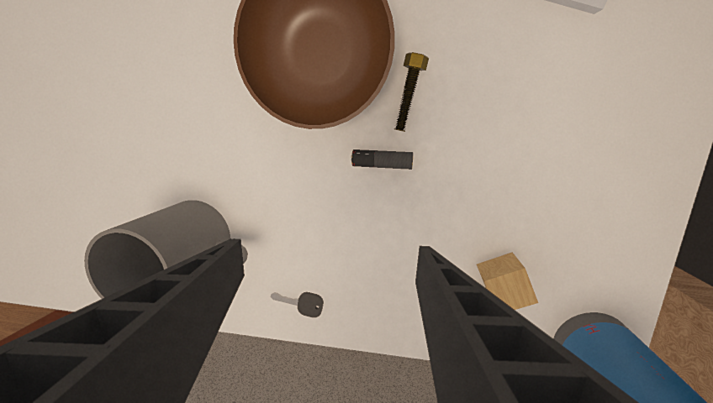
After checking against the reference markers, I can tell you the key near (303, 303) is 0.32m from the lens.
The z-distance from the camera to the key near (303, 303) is 0.32m.
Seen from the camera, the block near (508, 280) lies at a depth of 0.256m.
